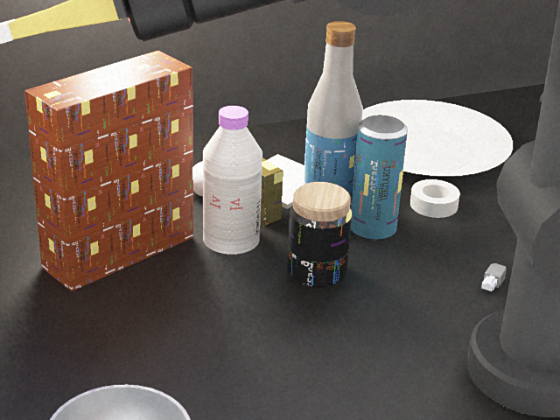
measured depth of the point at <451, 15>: 147.2 cm
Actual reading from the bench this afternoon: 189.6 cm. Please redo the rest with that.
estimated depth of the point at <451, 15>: 189.6 cm
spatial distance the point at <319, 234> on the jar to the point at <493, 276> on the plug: 25.1 cm
